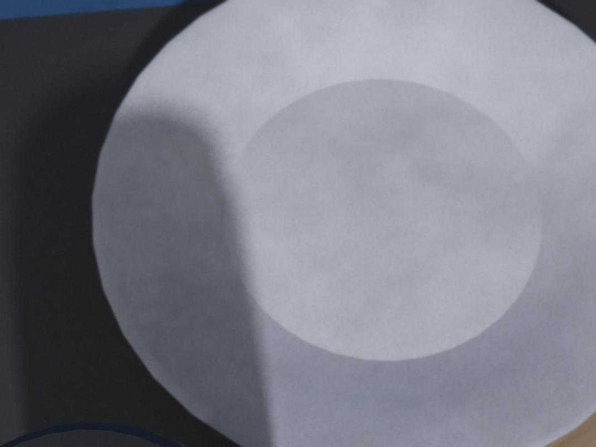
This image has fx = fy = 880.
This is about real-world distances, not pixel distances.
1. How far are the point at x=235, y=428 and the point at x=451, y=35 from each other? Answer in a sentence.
The segment joining the point at x=235, y=428 and the point at x=451, y=35 has a length of 17.8 cm.
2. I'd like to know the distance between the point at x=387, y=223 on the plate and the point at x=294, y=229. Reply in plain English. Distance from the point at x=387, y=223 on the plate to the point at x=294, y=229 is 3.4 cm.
Straight-line distance, the point at x=387, y=223 on the plate to the point at x=294, y=229: 3.4 cm.
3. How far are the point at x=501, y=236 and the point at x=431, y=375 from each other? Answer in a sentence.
The distance from the point at x=501, y=236 to the point at x=431, y=375 is 6 cm.
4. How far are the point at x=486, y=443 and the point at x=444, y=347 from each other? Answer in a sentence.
Going straight from the point at x=486, y=443 to the point at x=444, y=347 covers 4.1 cm.
